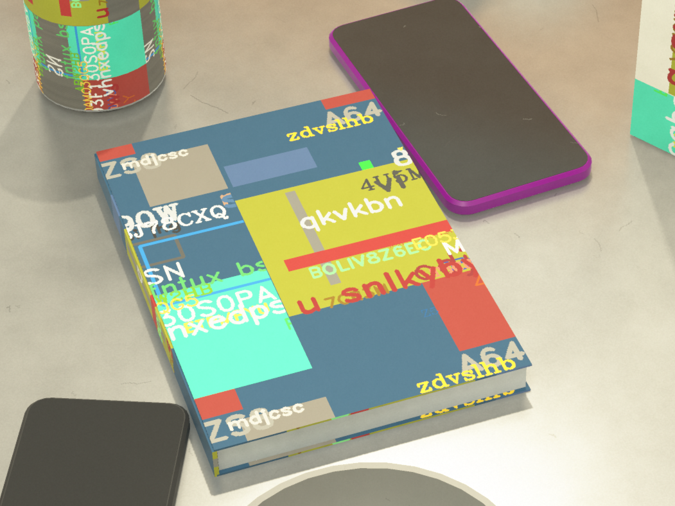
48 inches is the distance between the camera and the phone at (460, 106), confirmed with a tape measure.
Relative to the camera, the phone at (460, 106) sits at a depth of 48 inches.
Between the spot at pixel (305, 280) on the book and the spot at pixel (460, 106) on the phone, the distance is 7.7 inches.
